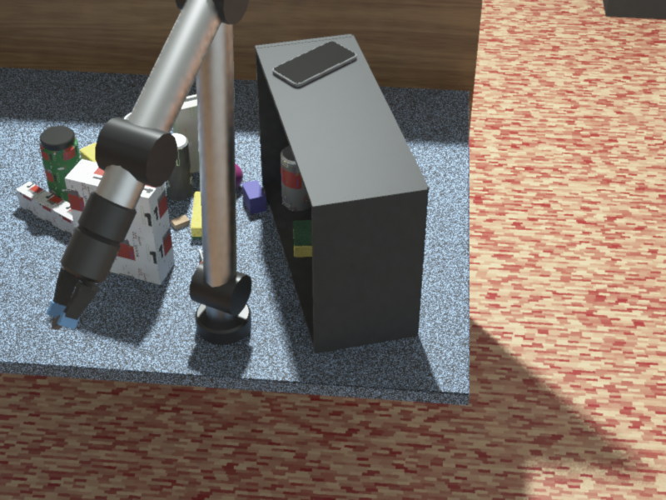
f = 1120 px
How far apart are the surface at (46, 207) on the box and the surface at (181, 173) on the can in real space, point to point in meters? 0.27
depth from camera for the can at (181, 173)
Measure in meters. 2.2
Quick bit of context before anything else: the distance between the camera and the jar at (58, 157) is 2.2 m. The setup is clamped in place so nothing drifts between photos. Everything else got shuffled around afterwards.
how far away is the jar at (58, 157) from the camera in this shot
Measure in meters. 2.2
